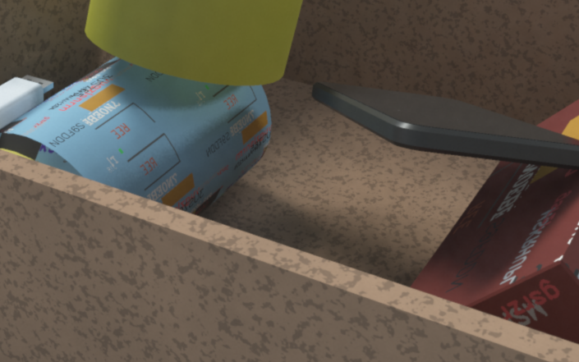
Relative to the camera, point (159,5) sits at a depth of 39.5cm.
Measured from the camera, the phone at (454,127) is 31.5cm away.
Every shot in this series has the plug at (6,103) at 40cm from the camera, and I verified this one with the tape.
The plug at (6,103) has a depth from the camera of 40cm.
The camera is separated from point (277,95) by 58.9cm.
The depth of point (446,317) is 24.7cm.
